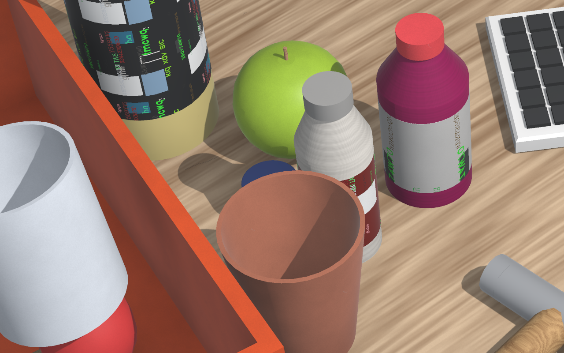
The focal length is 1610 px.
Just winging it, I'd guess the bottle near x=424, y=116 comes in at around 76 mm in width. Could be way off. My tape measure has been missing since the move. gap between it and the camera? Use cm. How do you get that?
Physical size ~ 5.8 cm
Edges: (379, 112), (469, 108)
Size in pixels = sqrt((469 - 379)**2 + (112 - 108)**2) = 90 px
Distance from the camera = focal length * physical size / size in pixels = 1610 * 5.8 / 90 = 103.8 cm
